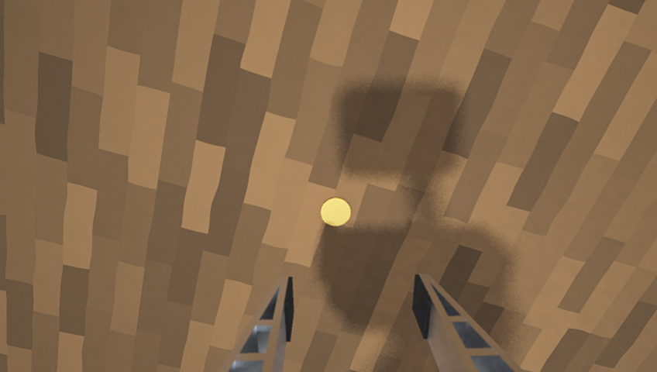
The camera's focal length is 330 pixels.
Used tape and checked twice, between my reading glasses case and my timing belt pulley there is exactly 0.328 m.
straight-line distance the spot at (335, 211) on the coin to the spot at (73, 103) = 0.156 m
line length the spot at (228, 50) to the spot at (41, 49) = 0.096 m
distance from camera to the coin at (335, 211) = 0.2 m
